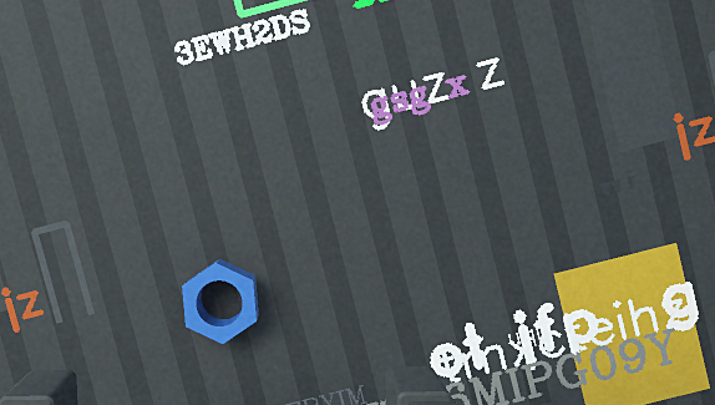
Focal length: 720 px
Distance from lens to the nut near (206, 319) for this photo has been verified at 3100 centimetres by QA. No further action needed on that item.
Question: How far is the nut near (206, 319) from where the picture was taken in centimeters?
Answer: That 3100 centimetres doesn't fit this picture. I'd estimate 19.2 centimetres.

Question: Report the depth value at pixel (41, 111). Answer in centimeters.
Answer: 19.5 centimetres

